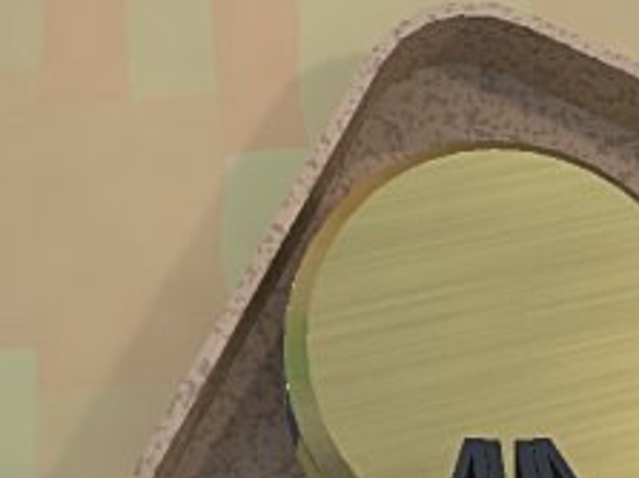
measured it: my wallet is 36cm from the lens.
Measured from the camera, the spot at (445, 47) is 22.6cm away.
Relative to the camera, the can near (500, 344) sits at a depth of 17.3cm.
